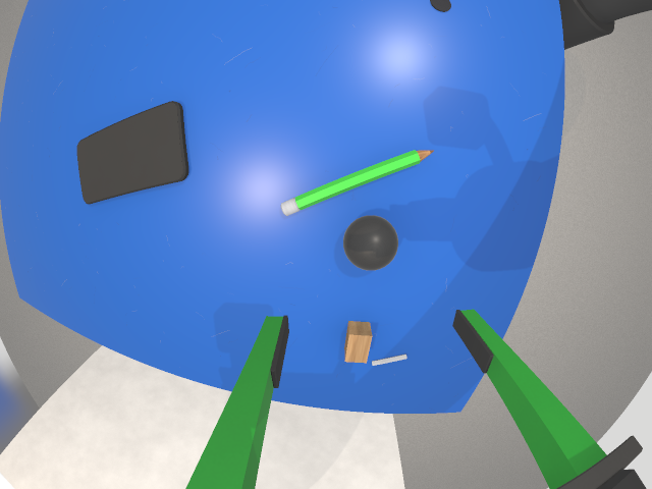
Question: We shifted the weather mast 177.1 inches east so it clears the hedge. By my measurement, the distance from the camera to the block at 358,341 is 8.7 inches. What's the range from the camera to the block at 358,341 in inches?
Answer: 8.7

